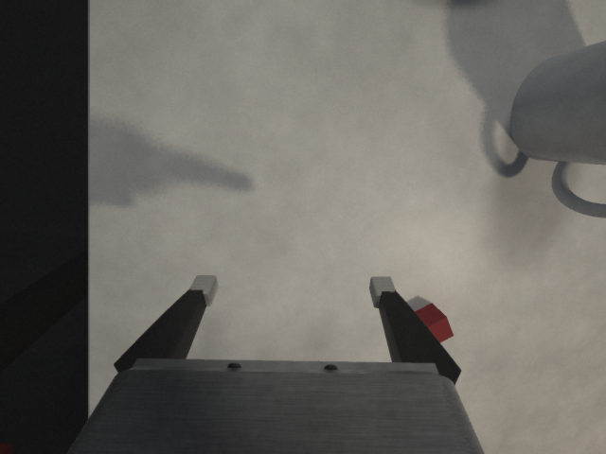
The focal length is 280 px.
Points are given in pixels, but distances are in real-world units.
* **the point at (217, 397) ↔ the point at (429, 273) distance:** 23.3 cm.
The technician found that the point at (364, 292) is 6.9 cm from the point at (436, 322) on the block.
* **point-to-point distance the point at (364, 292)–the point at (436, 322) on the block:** 6.9 cm.
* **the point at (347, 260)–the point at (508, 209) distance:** 15.8 cm.
